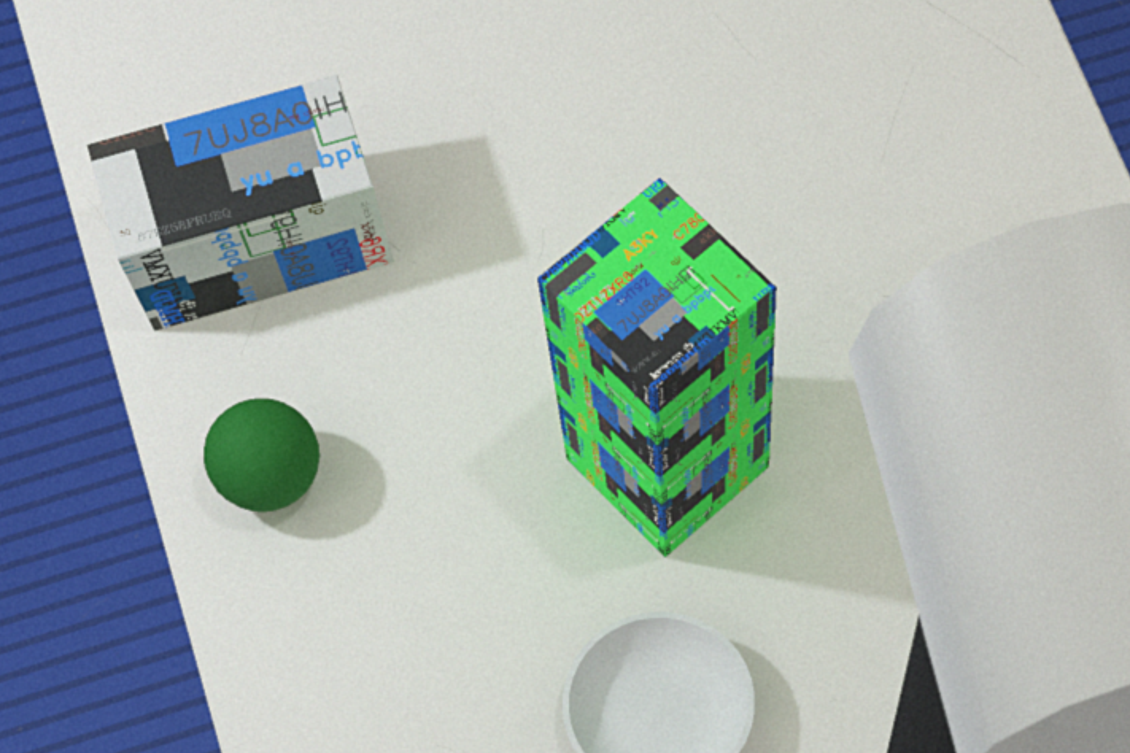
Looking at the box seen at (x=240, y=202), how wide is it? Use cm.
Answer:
12.5 cm
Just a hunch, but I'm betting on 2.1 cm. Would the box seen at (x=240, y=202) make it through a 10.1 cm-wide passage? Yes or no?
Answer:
no
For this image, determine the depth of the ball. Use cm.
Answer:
111.5 cm
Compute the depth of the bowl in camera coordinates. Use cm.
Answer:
112.5 cm
